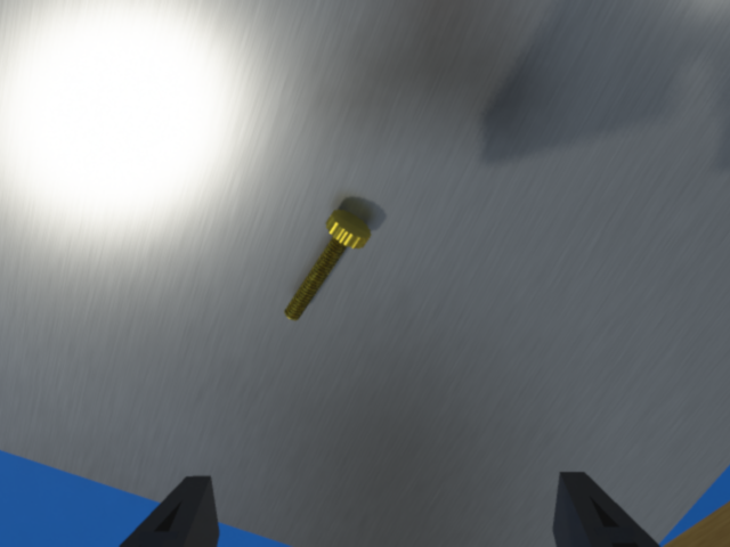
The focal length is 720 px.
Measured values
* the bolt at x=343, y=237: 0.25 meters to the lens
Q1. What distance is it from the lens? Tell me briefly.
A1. Depth: 0.25 meters.

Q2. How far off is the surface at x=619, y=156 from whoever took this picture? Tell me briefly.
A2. That's 0.244 meters.

